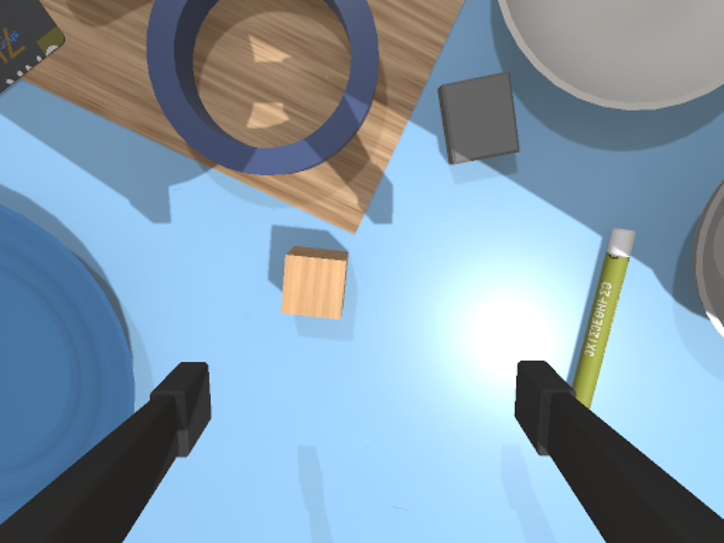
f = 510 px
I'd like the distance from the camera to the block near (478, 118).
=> Roughly 23.1 cm from the viewpoint.
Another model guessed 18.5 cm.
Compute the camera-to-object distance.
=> Close to 23.1 cm.
